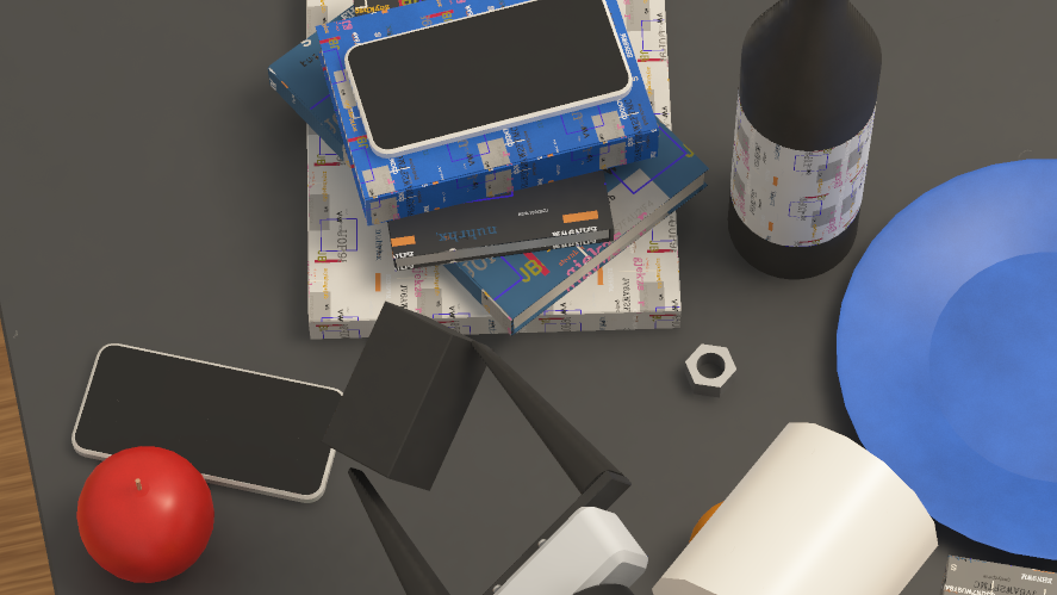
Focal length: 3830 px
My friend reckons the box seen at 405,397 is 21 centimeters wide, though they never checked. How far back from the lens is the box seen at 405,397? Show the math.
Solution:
Actual size ≈ 6.1 cm
Endpoints: (353, 373), (461, 421)
Apparent size = √((461 − 353)² + (421 − 373)²) = 118 px
Depth = focal length × actual size ÷ apparent size = 3830 × 6.1 ÷ 118 = 198.0 cm
